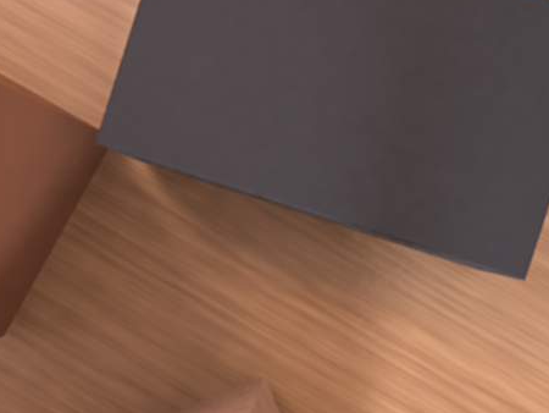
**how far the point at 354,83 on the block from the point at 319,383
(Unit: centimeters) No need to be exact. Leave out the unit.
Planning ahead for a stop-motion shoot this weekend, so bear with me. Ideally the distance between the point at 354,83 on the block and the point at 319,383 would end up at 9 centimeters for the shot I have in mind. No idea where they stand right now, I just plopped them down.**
7

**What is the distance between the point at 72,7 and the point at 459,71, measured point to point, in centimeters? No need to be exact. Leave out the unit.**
9

